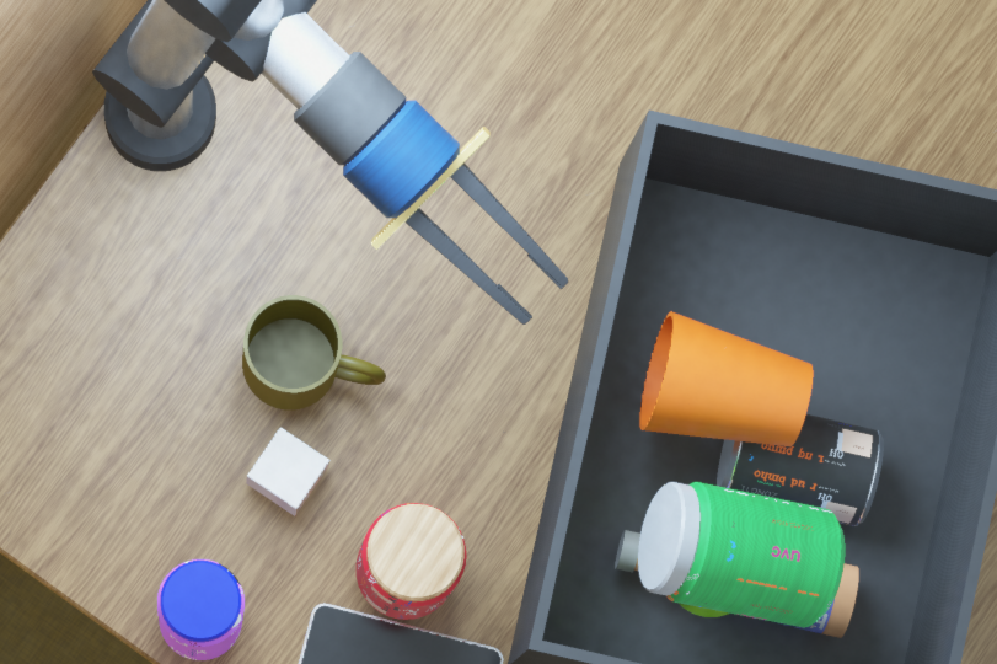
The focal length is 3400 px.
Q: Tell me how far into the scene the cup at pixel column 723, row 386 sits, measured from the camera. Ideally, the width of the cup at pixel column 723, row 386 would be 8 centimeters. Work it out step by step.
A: Physical size ≈ 7.4 cm
Opposite edges: (715, 437), (740, 338)
Size in pixels = √((740 − 715)² + (437 − 338)²) = 102 px
Depth = focal length × physical size ÷ size in pixels = 3400 × 7.4 ÷ 102 = 246.7 cm
